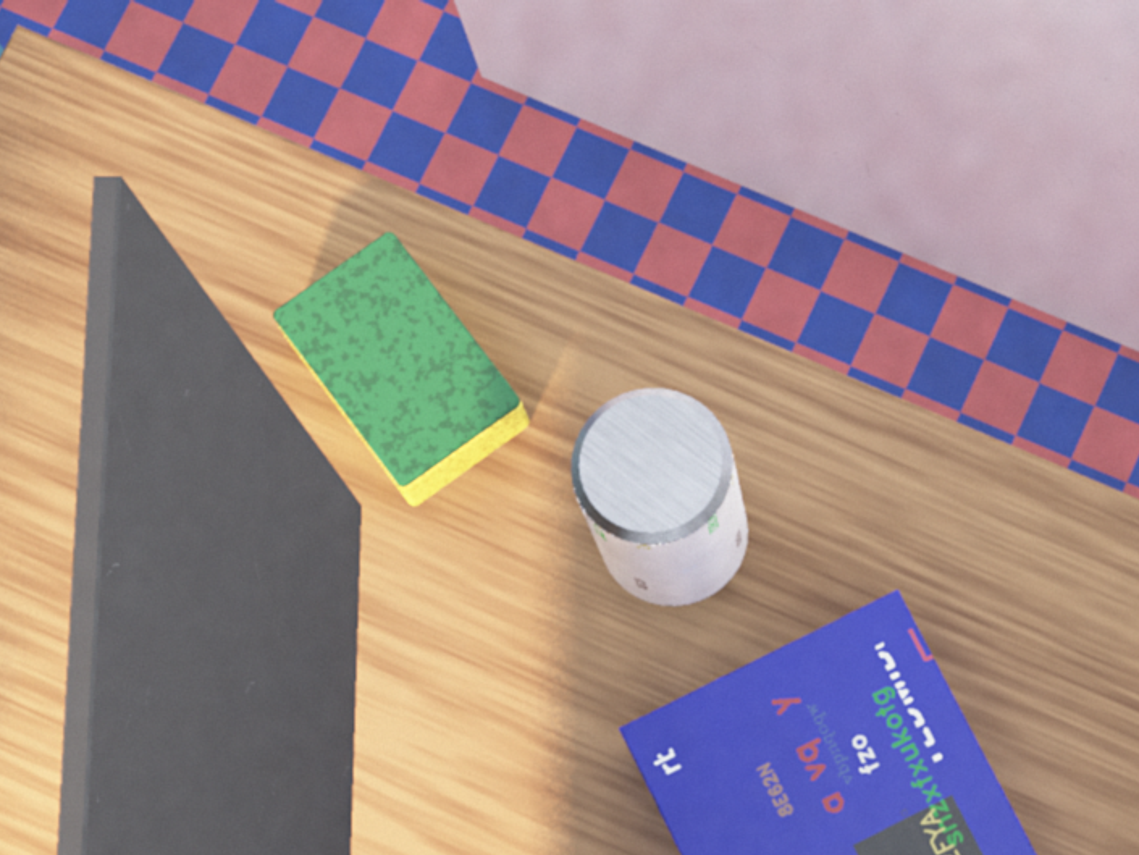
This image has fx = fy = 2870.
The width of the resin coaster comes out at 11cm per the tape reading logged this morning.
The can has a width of 6.3cm.
